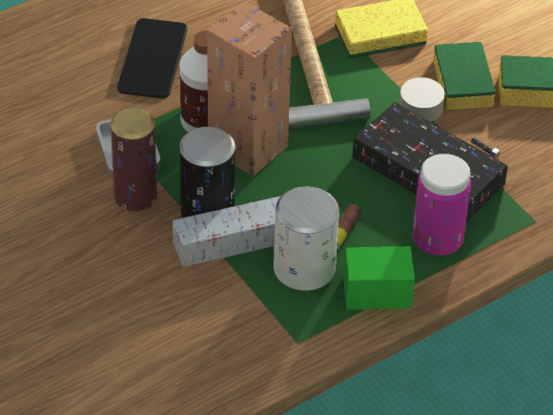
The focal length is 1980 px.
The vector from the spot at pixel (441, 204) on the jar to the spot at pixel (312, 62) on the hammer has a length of 0.36 m.
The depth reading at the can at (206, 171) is 2.34 m.
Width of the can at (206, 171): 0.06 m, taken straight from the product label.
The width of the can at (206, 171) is 0.06 m.
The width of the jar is 0.06 m.
